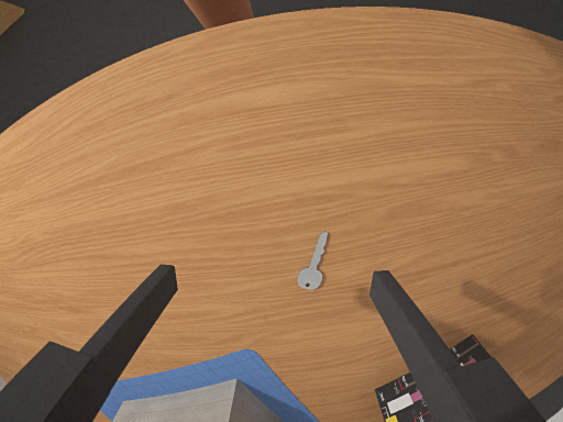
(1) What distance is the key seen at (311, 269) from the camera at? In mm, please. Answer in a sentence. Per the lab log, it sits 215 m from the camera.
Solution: That 215 m doesn't fit this picture. I'd estimate 215 millimeters.
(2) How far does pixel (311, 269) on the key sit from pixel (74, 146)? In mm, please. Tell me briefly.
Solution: Looks like 246 millimeters.
